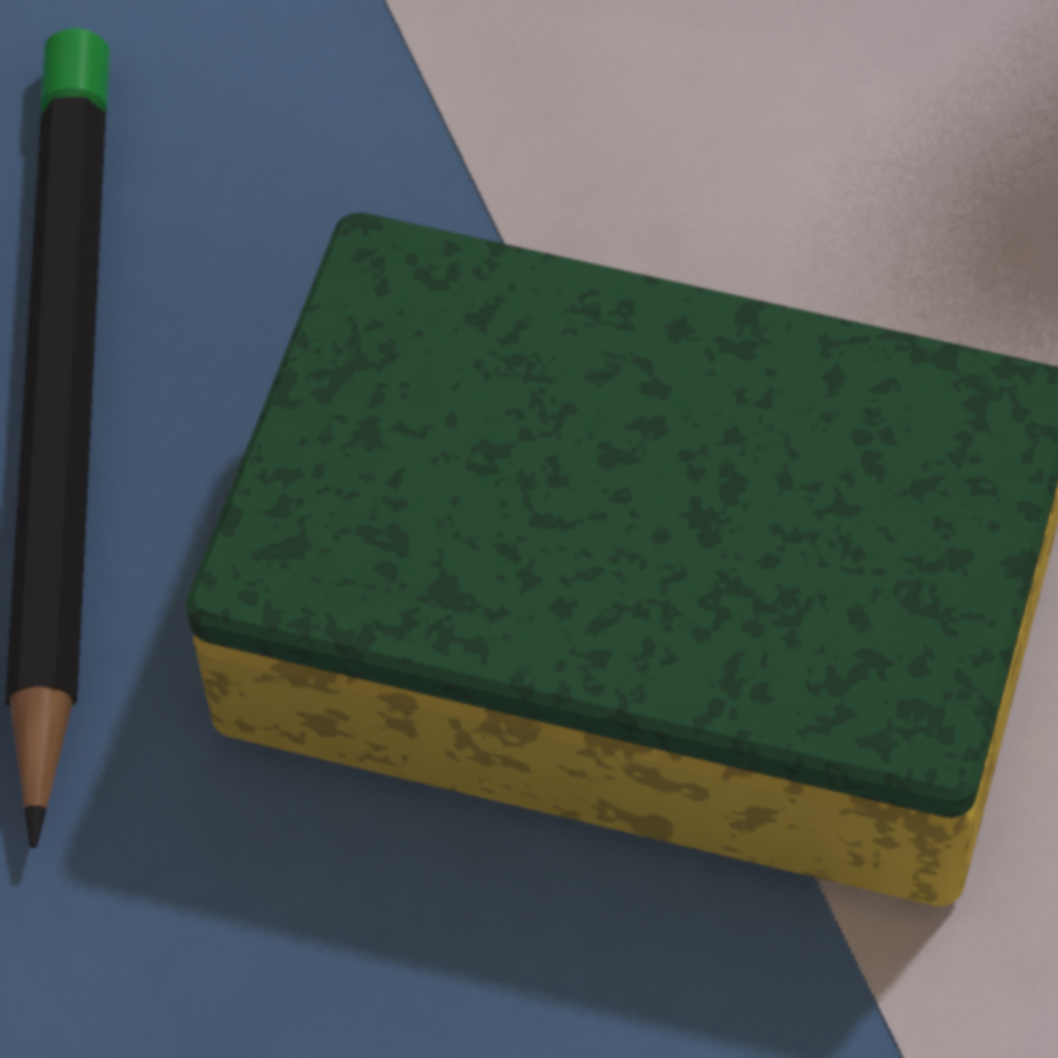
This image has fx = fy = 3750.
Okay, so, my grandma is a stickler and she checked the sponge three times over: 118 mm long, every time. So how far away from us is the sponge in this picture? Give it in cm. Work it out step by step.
Physical size = 11.8 cm (as stated)
Endpoints: (243, 455), (1026, 643)
Size in the image = sqrt((1026 - 243)^2 + (643 - 455)^2) = 805 px
Distance = focal length * physical size / size in the image = 3750 * 11.8 / 805 = 55.0 cm
